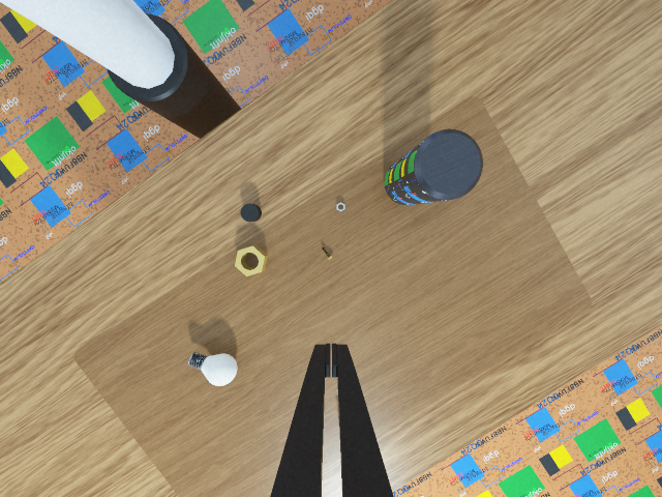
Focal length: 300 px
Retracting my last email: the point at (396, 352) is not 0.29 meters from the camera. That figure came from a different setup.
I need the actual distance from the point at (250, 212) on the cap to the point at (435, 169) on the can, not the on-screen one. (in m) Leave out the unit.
0.21
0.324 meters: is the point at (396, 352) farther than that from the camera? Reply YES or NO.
YES.
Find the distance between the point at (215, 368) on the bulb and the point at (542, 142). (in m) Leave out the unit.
0.463
